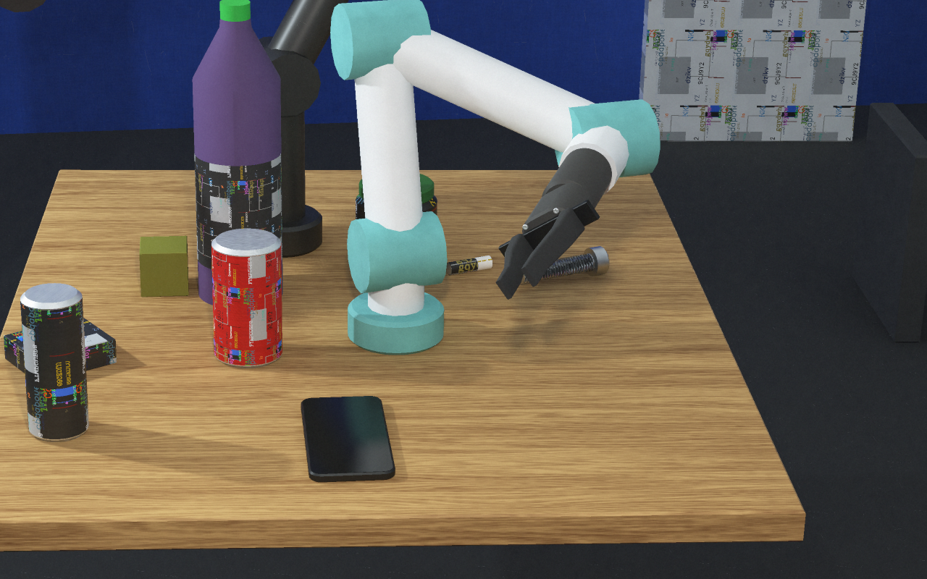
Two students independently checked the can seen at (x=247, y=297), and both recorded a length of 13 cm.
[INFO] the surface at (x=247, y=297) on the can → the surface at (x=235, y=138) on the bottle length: 18 cm
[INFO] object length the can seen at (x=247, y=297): 13 cm
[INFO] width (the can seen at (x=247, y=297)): 6 cm
